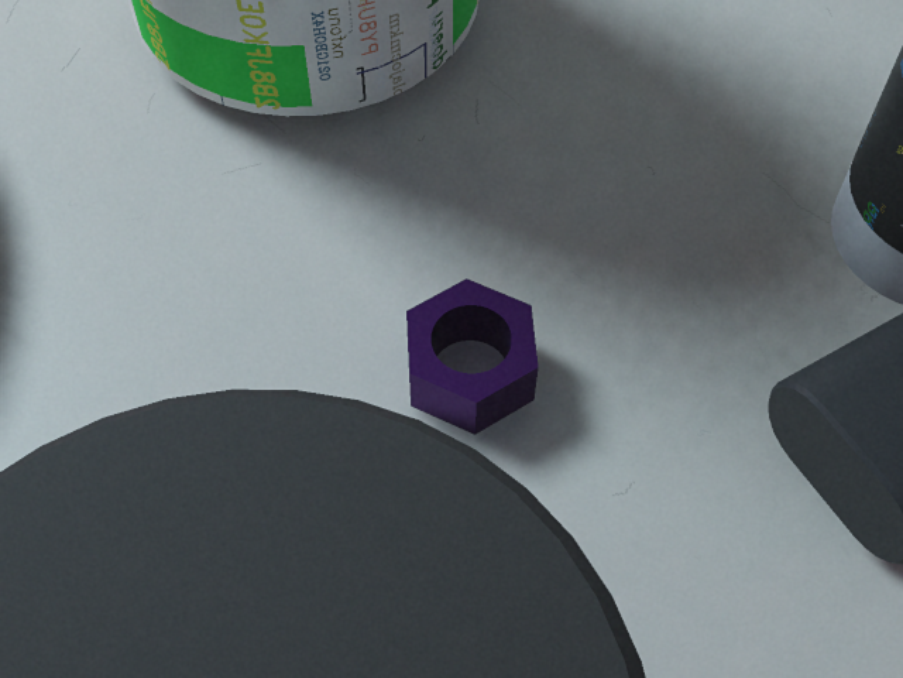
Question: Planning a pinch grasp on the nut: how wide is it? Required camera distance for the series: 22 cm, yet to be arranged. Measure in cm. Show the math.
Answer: Distance from the camera ≈ 23.7 cm
Endpoints: (408, 359), (536, 353)
Size in the image = sqrt((536 - 408)^2 + (359 - 353)^2) = 128 px
Focal length ≈ 1190 px
True size = distance from the camera * size in the image / focal length = 23.7 * 128 / 1190 = 2.5 cm
